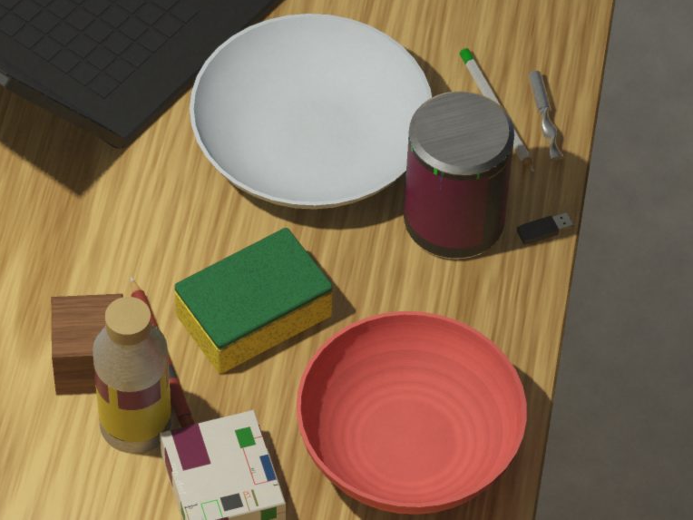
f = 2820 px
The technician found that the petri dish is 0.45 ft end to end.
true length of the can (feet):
0.4
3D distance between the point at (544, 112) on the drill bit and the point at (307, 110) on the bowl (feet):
0.6
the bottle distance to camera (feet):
6.1
